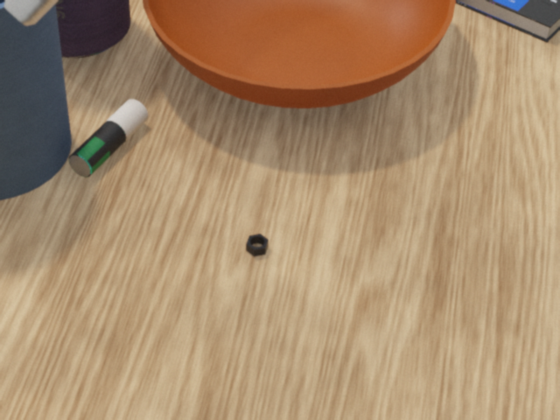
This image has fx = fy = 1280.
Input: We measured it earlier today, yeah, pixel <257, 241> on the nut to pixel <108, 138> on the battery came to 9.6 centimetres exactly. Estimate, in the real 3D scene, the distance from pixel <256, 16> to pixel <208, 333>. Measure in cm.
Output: 23 centimetres
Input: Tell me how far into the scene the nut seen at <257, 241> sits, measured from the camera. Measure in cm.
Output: 60.6 centimetres
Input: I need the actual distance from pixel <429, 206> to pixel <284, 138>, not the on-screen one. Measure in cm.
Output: 8.5 centimetres
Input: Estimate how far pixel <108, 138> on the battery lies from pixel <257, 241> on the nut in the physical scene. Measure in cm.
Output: 9.6 centimetres
